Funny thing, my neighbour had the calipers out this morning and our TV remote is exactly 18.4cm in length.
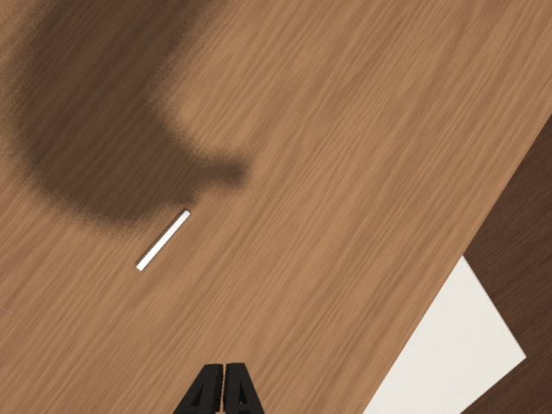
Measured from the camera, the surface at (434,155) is 36.7cm away.
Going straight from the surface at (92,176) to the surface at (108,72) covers 6.8cm.
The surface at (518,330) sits 131.5cm from the camera.
